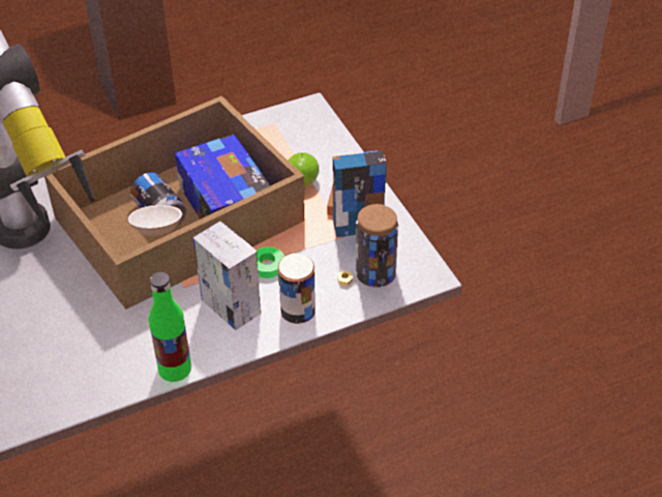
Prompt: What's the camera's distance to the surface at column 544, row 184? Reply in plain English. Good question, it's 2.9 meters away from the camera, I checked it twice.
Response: It's 2.9 meters, as stated.

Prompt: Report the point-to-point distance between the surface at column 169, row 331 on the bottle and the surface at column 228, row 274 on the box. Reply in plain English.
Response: I get 0.12 meters.

